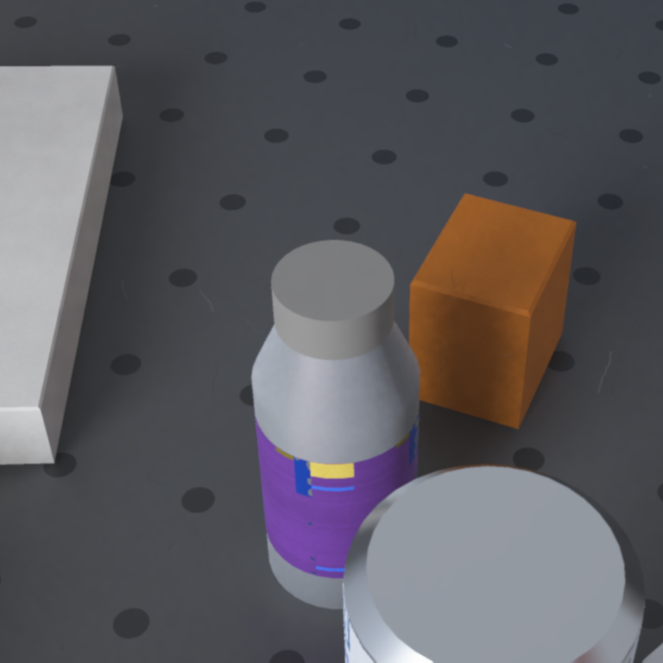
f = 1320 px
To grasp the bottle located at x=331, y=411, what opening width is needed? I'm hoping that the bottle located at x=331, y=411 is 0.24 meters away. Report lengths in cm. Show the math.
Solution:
Distance ≈ 34.5 cm
Edge pixels: (255, 424), (418, 424)
Apparent size = 418 − 255 = 163 px
True size = distance × apparent size / focal length = 34.5 × 163 / 1320 = 4.3 cm
